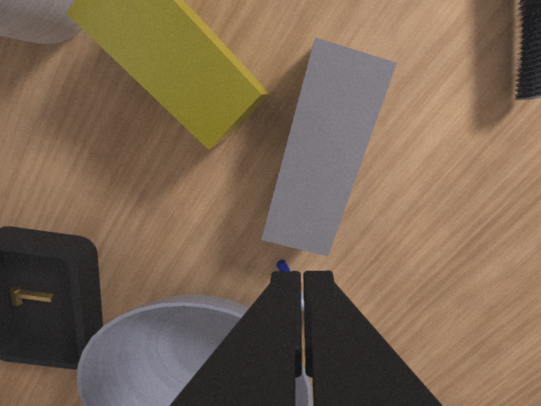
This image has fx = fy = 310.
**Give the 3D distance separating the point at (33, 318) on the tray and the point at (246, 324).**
31.6 cm.

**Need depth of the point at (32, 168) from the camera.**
25.3 cm.

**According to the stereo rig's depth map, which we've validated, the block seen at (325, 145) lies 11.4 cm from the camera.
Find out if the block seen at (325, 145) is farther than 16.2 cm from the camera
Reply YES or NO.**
NO.

